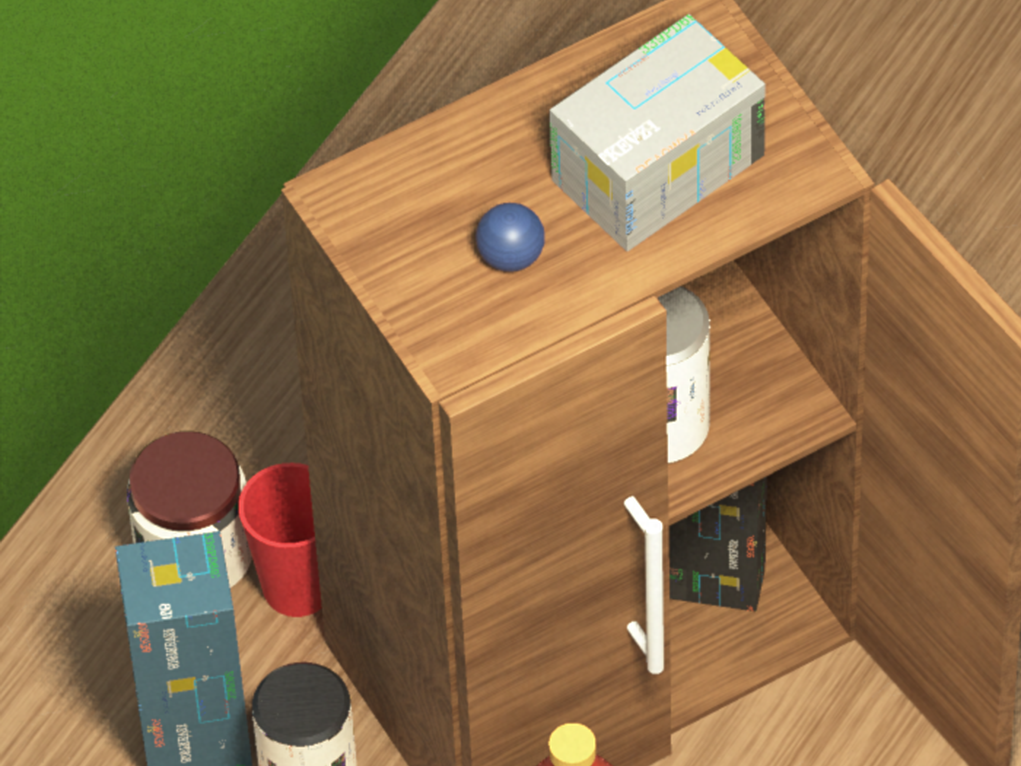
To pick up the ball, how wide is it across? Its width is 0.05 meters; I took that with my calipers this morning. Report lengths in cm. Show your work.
True size ~ 5.0 cm (your figure)
There's nothing to calculate: the width is 5.0 cm.
